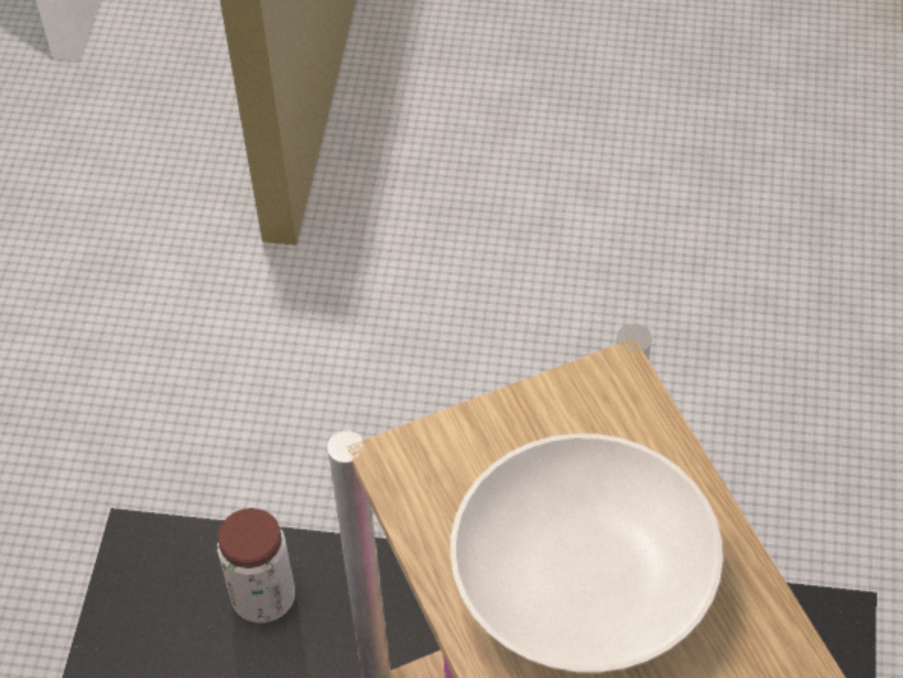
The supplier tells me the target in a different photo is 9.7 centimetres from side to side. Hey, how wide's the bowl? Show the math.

Distance ≈ 96.4 cm
Edges: (450, 552), (721, 552)
Apparent size = 721 − 450 = 271 px
Focal length ≈ 1760 px
Actual size = distance × apparent size ÷ focal length = 96.4 × 271 ÷ 1760 = 14.8 cm
